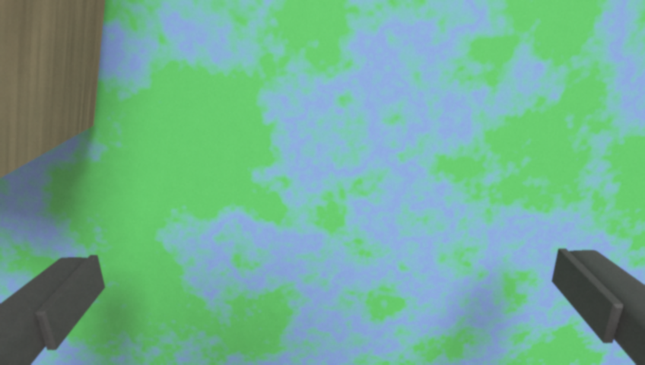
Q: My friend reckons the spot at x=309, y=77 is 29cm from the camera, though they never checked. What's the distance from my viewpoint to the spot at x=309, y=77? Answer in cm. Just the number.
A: 11.2
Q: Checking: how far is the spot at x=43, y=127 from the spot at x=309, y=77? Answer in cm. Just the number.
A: 6
